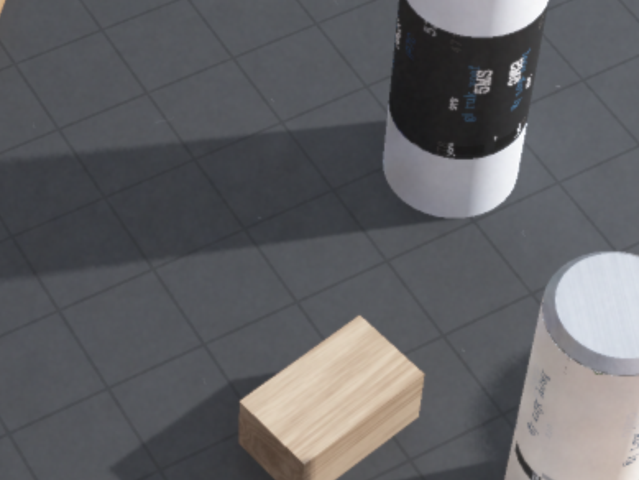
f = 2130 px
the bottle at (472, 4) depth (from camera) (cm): 82.9
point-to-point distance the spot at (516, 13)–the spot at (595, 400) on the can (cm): 17.4
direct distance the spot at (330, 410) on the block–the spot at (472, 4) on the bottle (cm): 16.7
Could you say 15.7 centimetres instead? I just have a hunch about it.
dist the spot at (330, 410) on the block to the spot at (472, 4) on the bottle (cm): 16.7
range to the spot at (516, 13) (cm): 83.8
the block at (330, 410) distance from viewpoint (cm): 83.4
